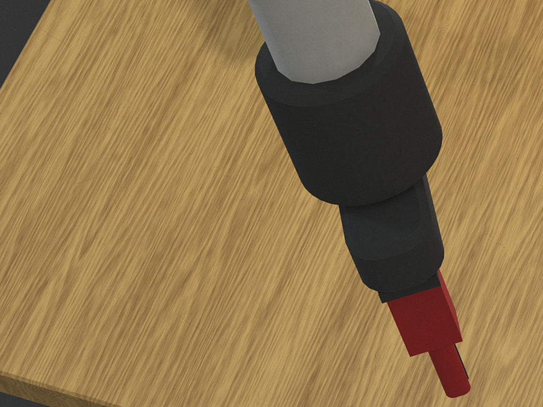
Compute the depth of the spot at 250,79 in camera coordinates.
It's about 55.4 in away.
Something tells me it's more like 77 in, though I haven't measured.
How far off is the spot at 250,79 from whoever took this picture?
55.4 in or so.
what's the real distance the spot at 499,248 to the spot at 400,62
approx 21.8 in
